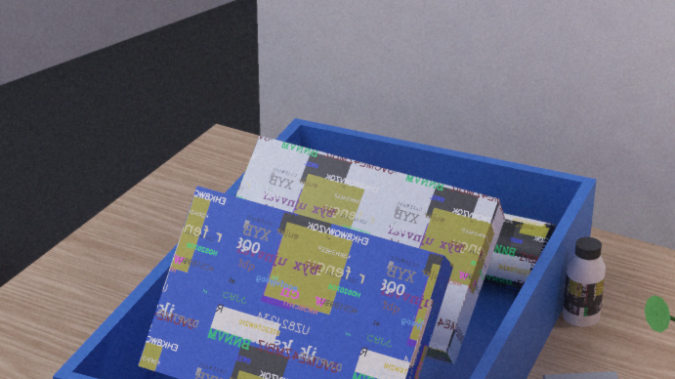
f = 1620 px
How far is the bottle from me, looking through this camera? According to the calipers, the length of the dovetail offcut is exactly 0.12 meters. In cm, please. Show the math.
Physical span ≈ 10.8 cm
Opposite edges: (580, 326), (589, 237)
Span in pixels = √((589 − 580)² + (326 − 237)²) = 89 px
Depth = focal length × physical span ÷ span in pixels = 1620 × 10.8 ÷ 89 = 196.6 cm
